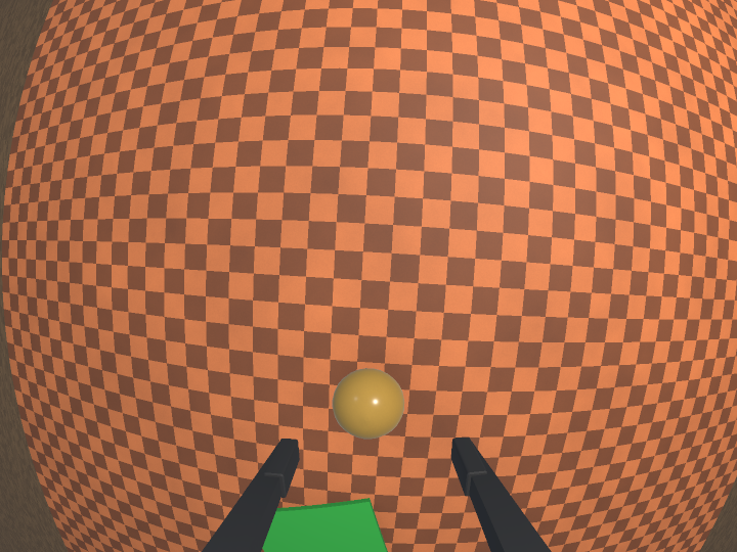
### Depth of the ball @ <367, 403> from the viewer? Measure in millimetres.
Looks like 178 mm.

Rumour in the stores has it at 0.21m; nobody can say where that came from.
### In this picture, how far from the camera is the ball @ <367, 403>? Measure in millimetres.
178 mm, roughly.

